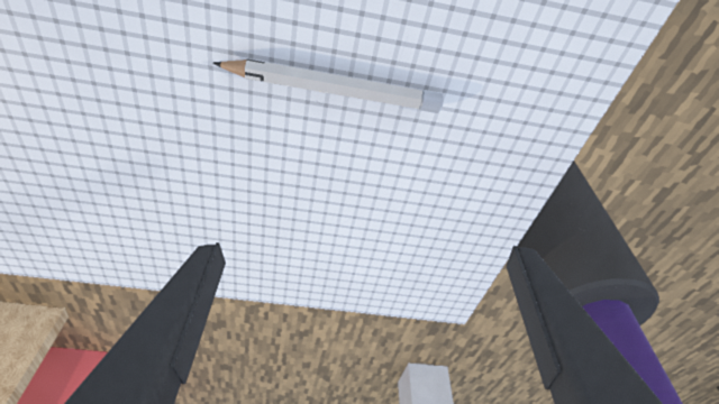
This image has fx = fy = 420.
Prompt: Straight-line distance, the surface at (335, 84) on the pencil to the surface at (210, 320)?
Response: 1772 millimetres

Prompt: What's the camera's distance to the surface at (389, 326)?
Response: 1794 millimetres

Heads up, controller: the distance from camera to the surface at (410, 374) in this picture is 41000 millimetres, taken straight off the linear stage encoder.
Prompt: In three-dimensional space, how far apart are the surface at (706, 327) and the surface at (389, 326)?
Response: 1363 millimetres

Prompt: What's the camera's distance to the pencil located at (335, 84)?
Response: 210 millimetres

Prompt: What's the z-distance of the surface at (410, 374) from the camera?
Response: About 1969 millimetres, going by the photo. Is 41000 millimetres a typo?

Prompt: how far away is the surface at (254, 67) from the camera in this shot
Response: 206 millimetres

